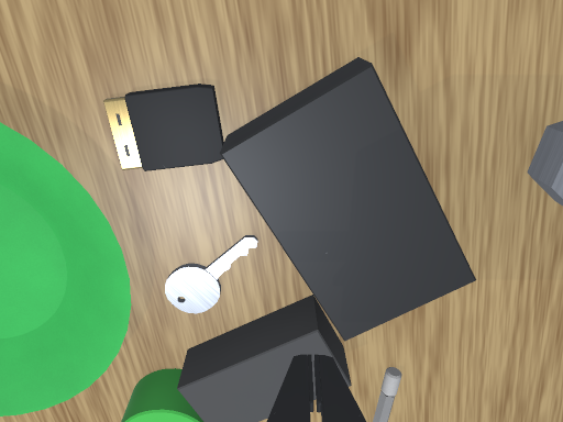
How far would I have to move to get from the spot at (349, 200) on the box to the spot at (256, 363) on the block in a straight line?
93 mm
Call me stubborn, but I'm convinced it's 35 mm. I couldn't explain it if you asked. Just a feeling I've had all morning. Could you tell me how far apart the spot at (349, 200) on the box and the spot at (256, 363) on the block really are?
93 mm
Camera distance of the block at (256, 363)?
212 mm
